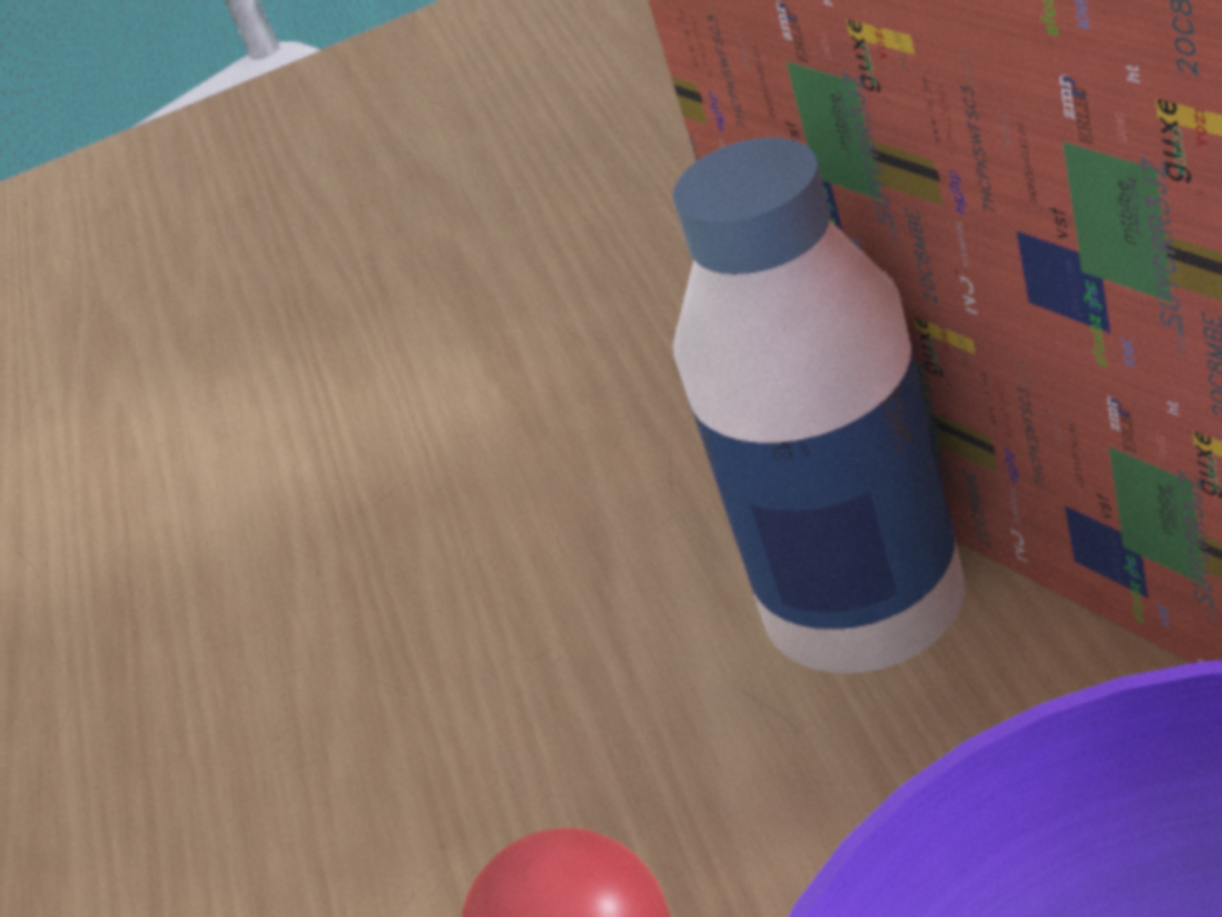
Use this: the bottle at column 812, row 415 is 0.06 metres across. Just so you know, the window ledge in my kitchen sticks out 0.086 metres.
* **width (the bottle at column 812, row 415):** 0.06 metres
